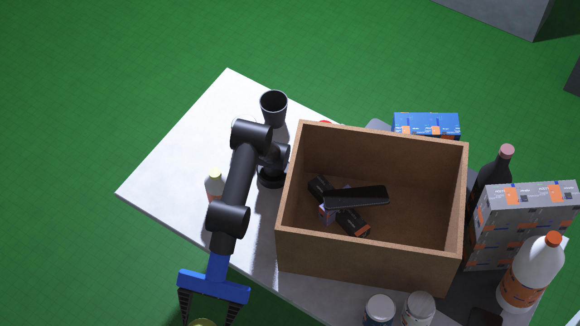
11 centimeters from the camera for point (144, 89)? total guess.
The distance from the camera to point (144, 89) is 287 centimeters.
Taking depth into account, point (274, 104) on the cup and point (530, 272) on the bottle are 82 centimeters apart.
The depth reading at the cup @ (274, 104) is 189 centimeters.
